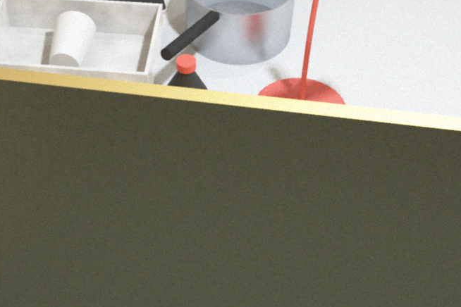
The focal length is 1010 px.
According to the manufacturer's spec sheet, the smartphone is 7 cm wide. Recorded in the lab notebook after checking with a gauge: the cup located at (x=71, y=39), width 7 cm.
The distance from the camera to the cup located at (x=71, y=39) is 179 cm.
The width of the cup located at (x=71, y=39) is 7 cm.
